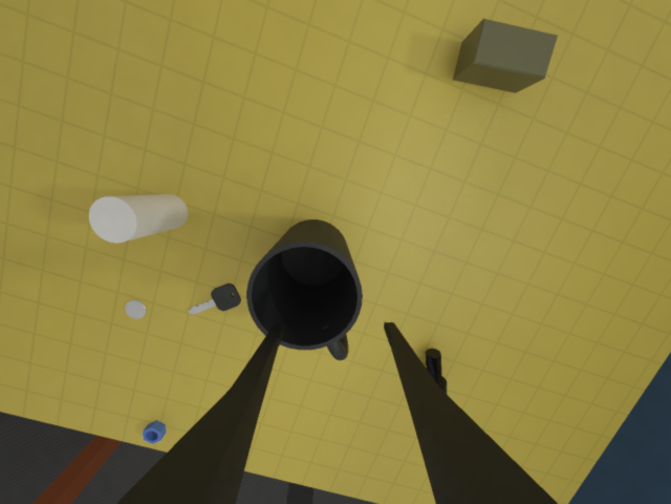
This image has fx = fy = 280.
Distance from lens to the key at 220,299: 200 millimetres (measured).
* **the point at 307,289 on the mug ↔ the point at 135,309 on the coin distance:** 126 millimetres
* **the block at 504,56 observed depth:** 149 millimetres
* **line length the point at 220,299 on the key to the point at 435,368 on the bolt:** 164 millimetres
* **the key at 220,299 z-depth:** 200 millimetres
